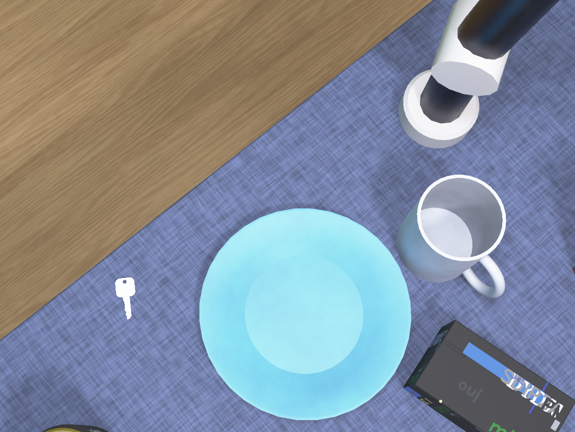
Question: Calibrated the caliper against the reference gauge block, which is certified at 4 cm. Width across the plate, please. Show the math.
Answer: Distance from the camera ≈ 85.2 cm
Edges: (199, 314), (410, 314)
Size in the image = 410 - 199 = 211 px
Focal length ≈ 890 px
Physical size = distance from the camera × size in the image / focal length = 85.2 × 211 / 890 = 20.2 cm
